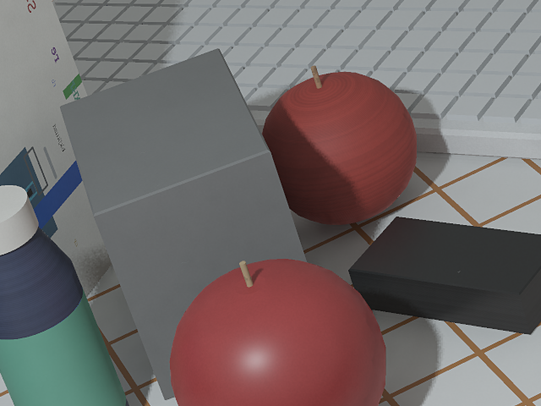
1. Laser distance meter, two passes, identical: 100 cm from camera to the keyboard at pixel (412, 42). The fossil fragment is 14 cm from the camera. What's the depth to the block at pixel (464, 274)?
about 82 cm
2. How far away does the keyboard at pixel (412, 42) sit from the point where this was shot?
100 cm
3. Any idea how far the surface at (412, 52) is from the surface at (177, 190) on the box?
about 22.8 cm
